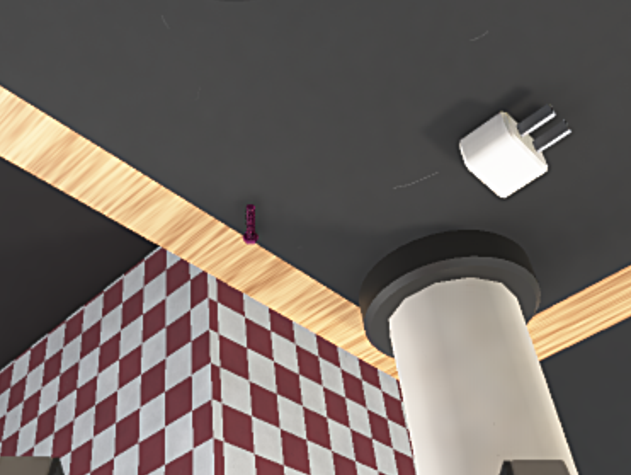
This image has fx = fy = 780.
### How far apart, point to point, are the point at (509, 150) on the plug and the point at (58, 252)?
108.7 centimetres.

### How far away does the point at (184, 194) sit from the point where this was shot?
34 centimetres.

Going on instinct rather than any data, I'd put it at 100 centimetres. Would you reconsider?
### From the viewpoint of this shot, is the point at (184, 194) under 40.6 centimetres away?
Yes.

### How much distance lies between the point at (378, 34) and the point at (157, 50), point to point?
8.1 centimetres.

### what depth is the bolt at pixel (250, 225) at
35.2 centimetres.

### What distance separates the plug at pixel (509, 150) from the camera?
31.8 centimetres.

